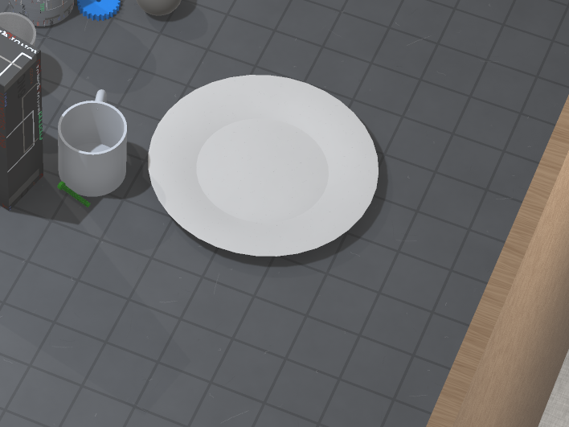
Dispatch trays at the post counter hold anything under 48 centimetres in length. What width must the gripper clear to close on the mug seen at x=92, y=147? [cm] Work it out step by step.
Distance ≈ 261.7 cm
Edge pixels: (58, 143), (126, 143)
Apparent size = 126 − 58 = 68 px
Focal length ≈ 2410 px
Actual size = distance × apparent size / focal length = 261.7 × 68 / 2410 = 7.4 cm
